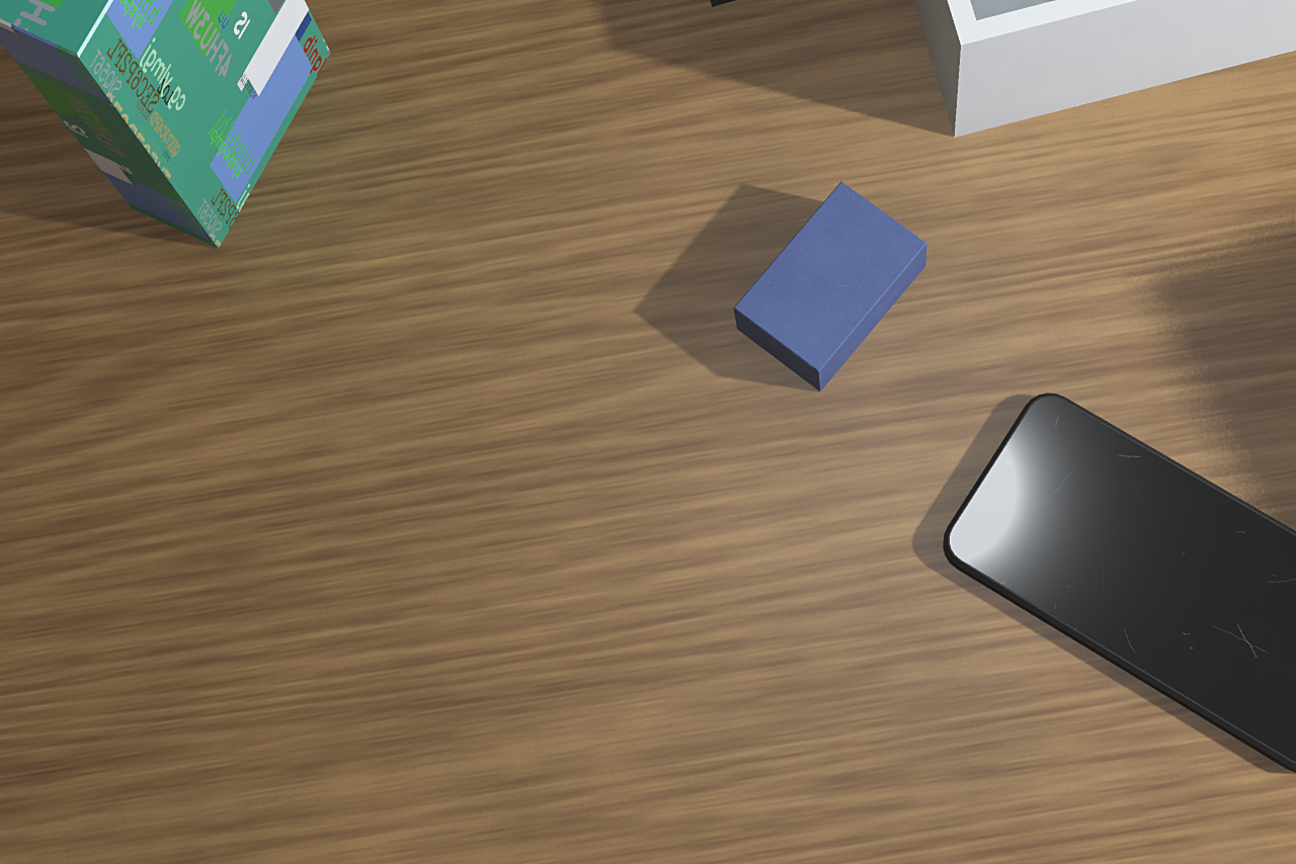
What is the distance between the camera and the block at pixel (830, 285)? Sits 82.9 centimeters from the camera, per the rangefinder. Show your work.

Distance from the camera ≈ 82.9 cm (your figure)
Answer: 82.9 cm
